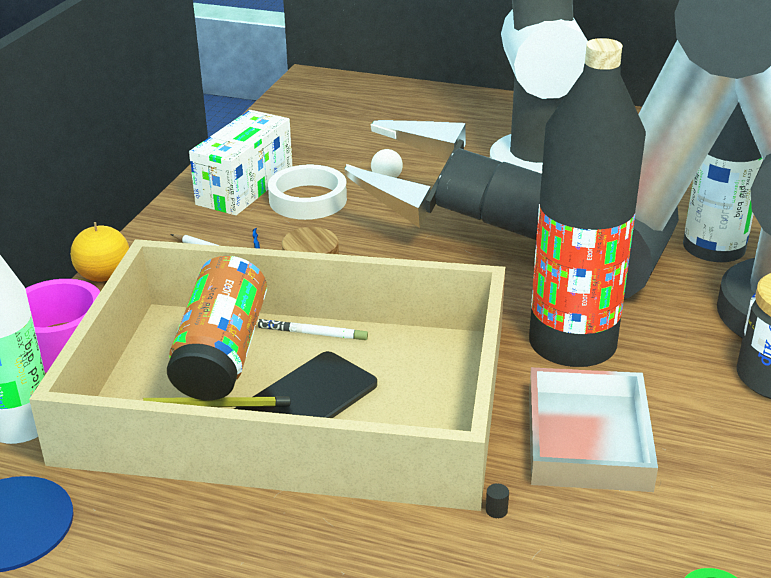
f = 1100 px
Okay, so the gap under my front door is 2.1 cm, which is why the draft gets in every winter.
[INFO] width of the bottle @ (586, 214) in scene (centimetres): 8.5
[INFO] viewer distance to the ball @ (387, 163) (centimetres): 135.8
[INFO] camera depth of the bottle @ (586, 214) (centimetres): 97
